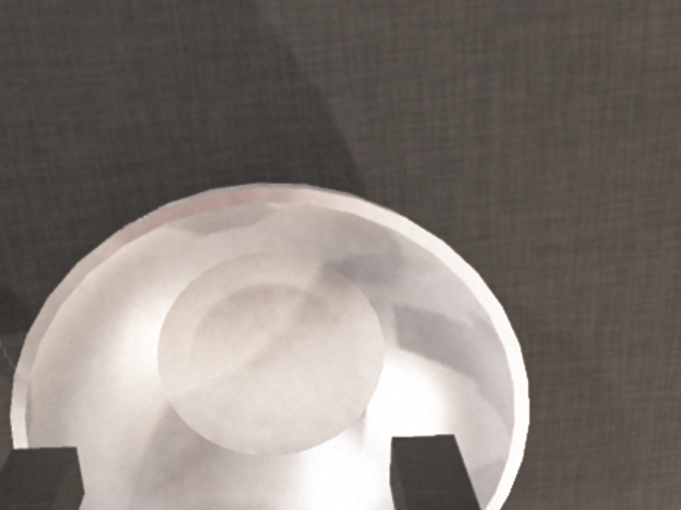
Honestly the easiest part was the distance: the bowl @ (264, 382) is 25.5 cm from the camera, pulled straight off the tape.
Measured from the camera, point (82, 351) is 22.1 cm away.
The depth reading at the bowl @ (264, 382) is 25.5 cm.
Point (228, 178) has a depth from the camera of 23.6 cm.
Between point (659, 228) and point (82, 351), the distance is 19.2 cm.
